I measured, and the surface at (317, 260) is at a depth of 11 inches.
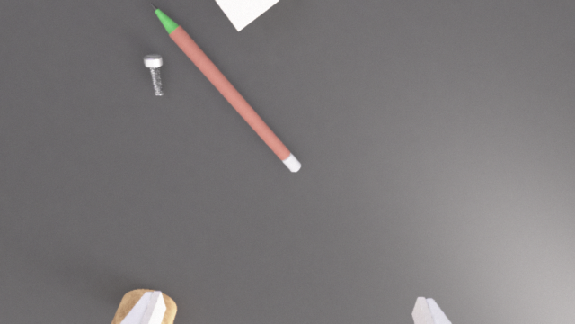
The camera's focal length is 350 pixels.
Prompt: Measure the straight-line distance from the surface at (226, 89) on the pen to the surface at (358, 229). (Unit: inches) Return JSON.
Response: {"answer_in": 5.6}

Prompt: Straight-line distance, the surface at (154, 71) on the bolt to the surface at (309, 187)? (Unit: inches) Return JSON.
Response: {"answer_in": 4.7}

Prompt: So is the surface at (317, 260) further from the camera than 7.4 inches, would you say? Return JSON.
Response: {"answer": true}

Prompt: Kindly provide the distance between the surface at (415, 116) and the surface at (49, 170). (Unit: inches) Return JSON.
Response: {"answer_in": 9.4}

